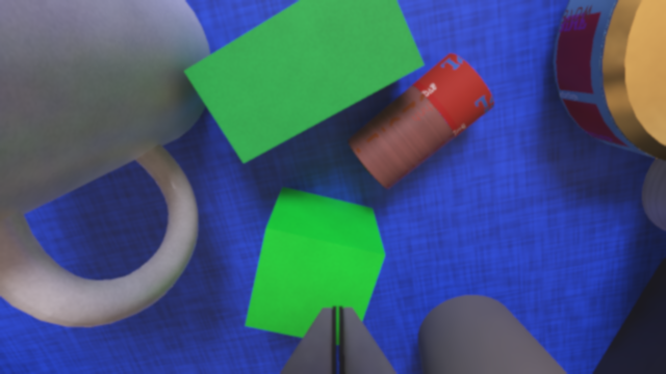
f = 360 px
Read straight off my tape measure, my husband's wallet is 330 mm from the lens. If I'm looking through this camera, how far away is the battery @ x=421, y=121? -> About 126 mm
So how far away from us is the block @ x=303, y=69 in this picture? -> About 107 mm
